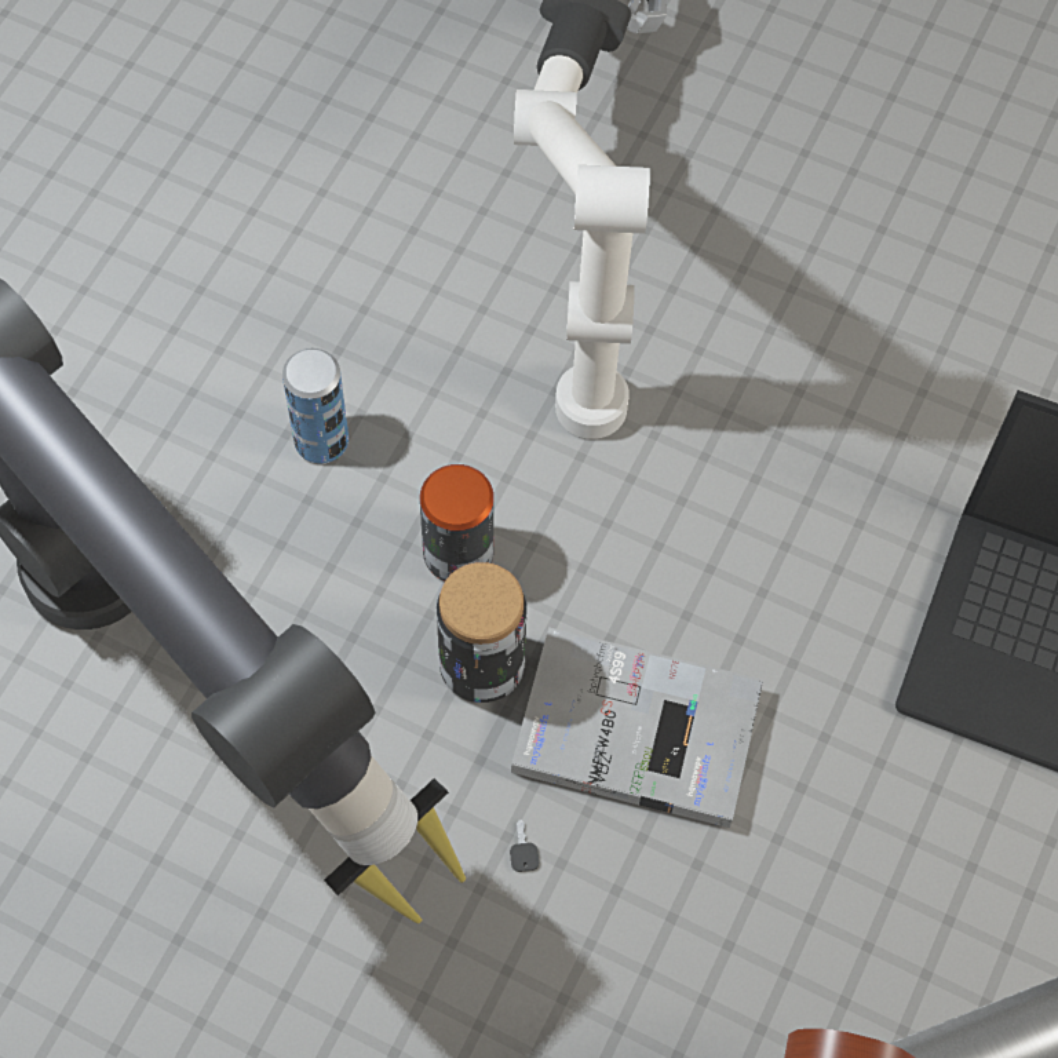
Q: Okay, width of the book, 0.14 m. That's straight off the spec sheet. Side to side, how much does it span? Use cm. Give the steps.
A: Actual size ≈ 14.0 cm (your figure)
No estimate is needed, so the answer is 14.0 cm.
